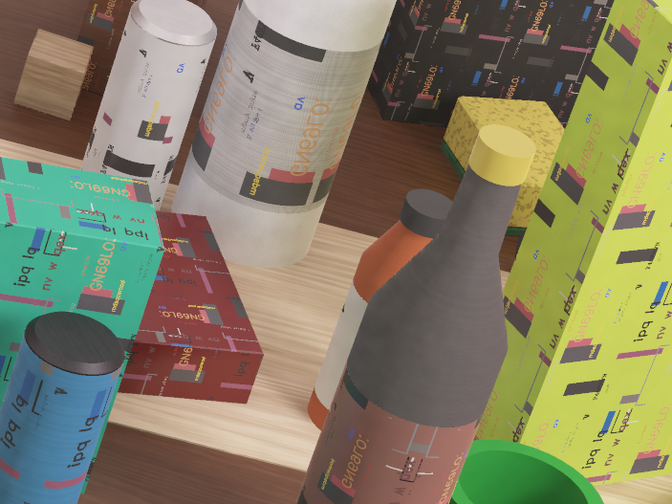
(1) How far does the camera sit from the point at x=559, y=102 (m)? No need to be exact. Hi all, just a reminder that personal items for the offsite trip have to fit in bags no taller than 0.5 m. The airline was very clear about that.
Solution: 2.7 m.
